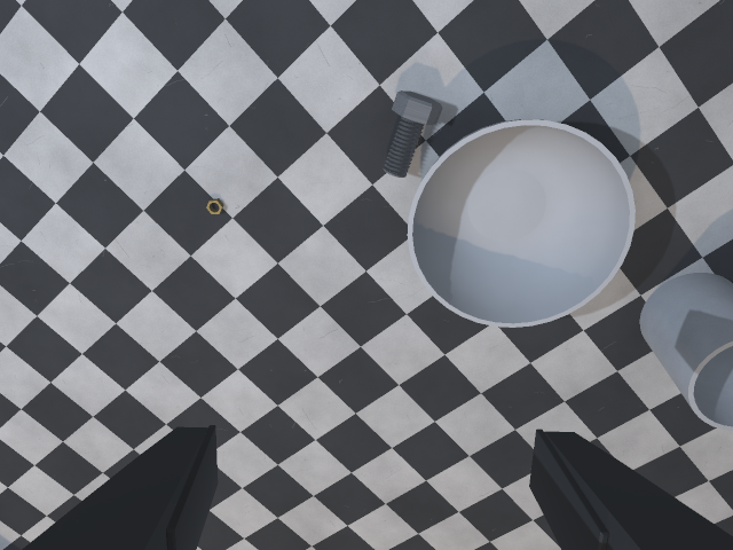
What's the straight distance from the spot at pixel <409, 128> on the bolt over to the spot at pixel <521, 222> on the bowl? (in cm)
About 10 centimetres.

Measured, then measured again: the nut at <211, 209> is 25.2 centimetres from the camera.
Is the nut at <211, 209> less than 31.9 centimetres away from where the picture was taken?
Yes.

